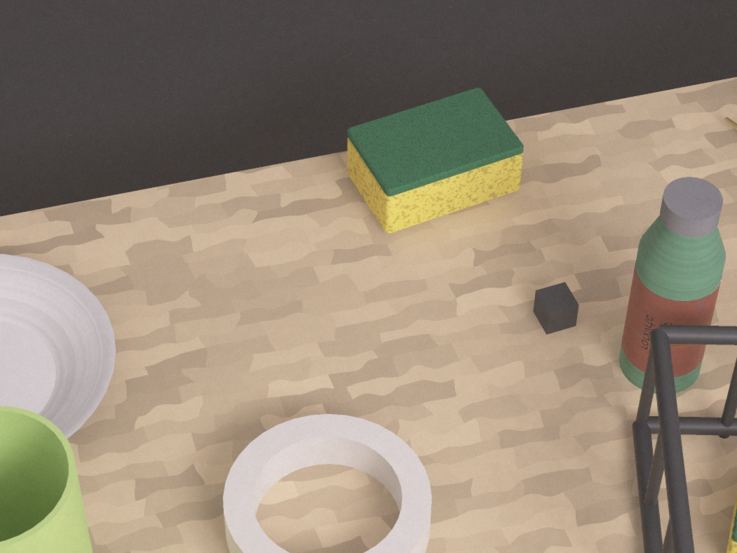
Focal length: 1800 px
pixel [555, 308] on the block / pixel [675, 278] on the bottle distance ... 4 in
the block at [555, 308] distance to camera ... 39.6 in
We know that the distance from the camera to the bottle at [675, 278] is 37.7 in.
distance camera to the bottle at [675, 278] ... 37.7 in
